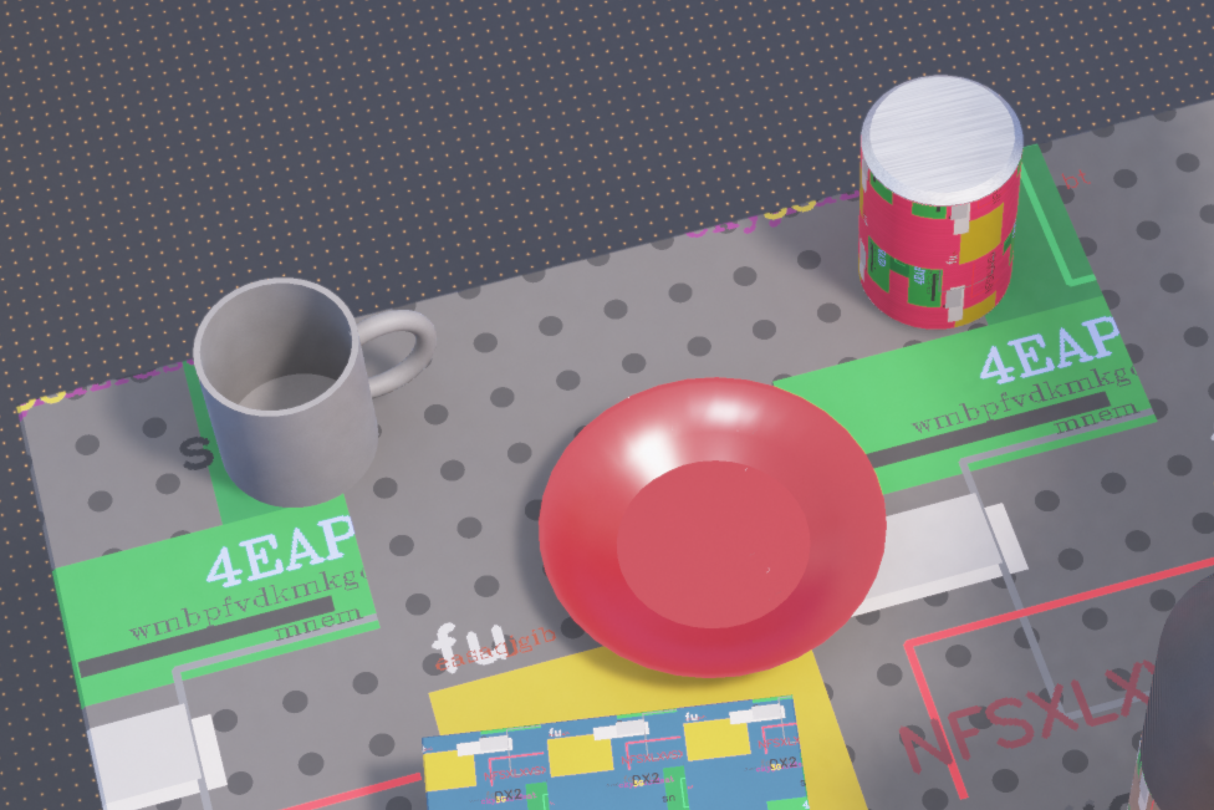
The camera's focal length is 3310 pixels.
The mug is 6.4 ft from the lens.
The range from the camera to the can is 6.1 ft.
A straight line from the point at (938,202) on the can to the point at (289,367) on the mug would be 1.3 ft long.
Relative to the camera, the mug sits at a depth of 6.4 ft.
